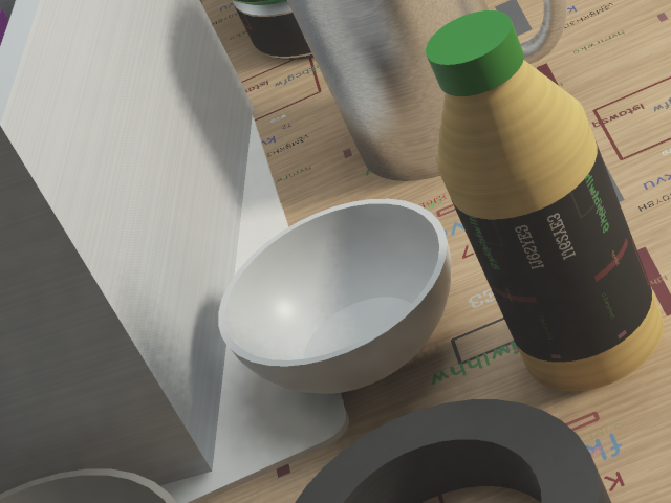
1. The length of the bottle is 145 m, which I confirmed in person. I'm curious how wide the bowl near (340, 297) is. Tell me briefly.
The bowl near (340, 297): about 90 millimeters.
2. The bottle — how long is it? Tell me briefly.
That 145 m doesn't fit this picture. I'd estimate 145 millimeters.
